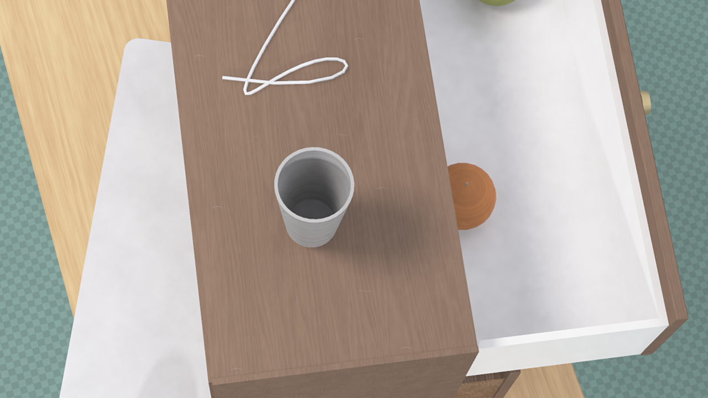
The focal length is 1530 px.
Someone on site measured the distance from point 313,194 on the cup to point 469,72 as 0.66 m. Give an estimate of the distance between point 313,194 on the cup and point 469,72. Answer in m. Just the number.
0.66
